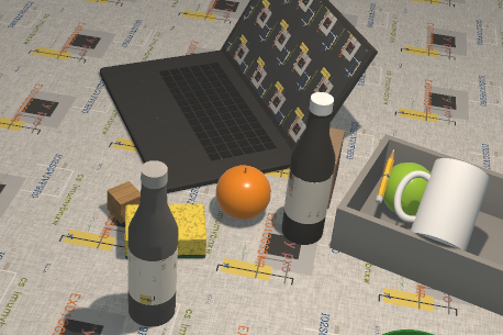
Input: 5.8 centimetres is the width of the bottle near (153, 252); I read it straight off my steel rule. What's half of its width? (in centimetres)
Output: 2.9 cm.
